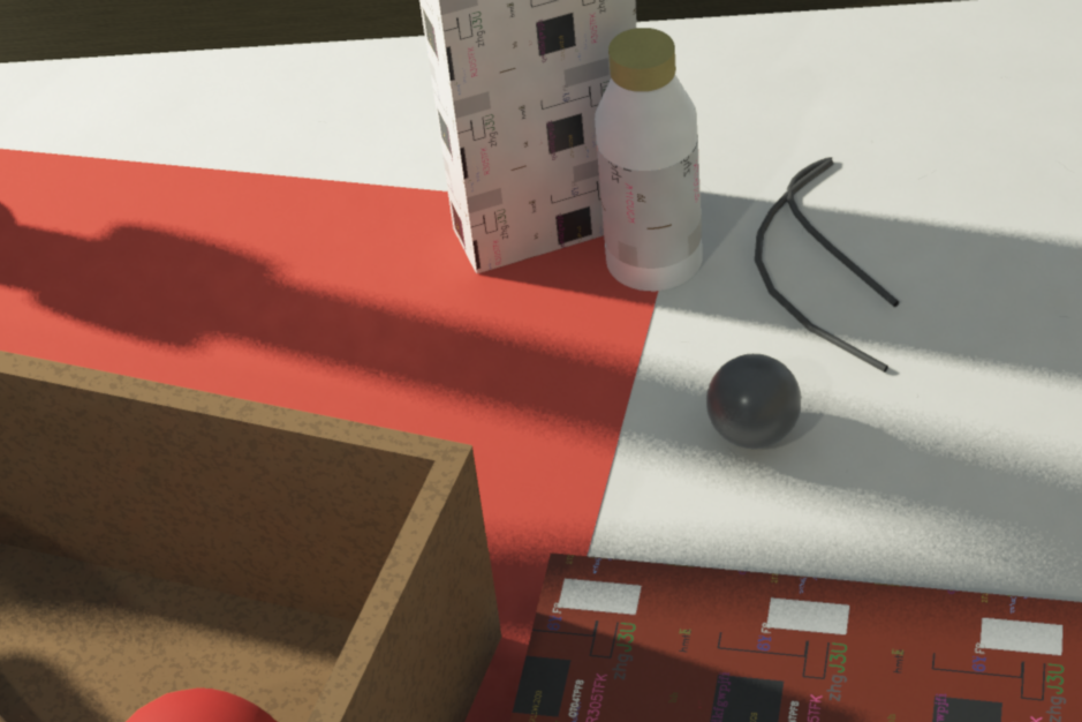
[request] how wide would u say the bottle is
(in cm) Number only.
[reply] 4.6
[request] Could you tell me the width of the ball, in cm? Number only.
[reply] 4.2
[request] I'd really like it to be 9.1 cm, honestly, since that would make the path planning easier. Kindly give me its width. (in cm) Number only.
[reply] 4.2
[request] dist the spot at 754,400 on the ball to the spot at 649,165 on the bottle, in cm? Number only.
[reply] 12.5
